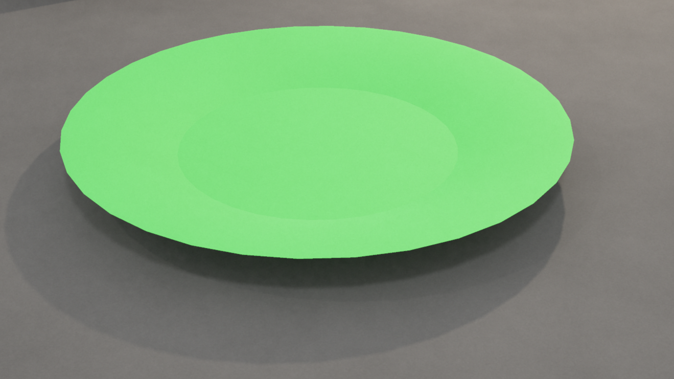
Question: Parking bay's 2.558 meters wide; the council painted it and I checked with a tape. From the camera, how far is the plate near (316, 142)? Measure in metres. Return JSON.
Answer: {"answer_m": 0.349}

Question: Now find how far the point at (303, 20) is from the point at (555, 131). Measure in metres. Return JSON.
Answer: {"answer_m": 0.182}

